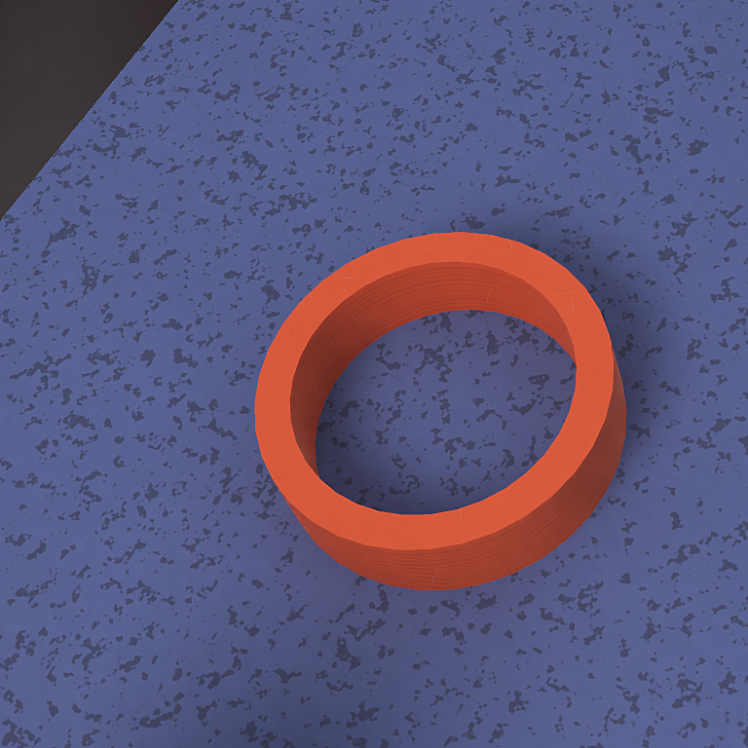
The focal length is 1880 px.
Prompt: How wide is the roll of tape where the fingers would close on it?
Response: 93 mm

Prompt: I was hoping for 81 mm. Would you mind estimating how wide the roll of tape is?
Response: Just about 93 mm.

